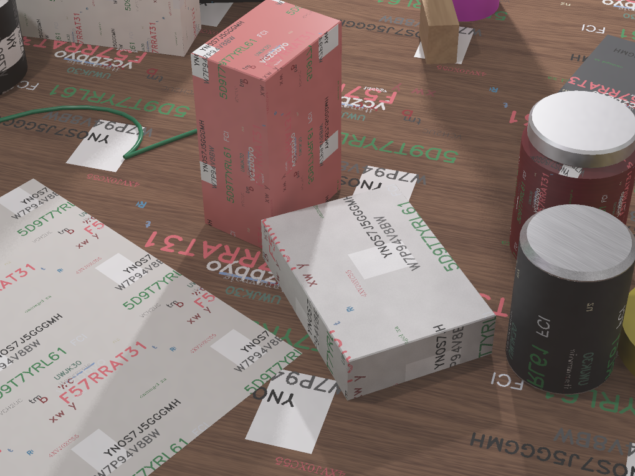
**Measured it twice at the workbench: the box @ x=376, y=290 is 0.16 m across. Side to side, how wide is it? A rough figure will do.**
0.16 m

